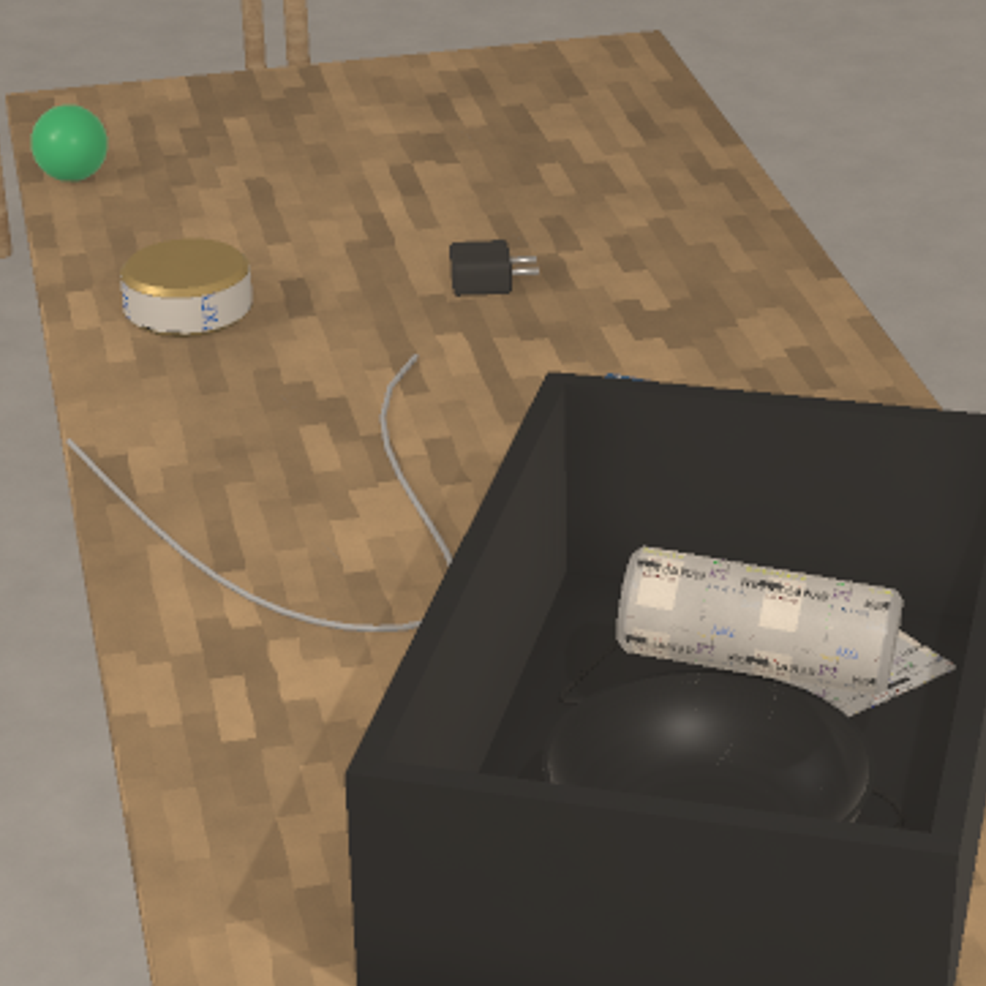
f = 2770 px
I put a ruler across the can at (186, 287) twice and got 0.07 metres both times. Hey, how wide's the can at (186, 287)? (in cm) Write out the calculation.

Physical span = 7.0 cm (from the question)
No estimate is needed, so the answer is 7.0 cm.
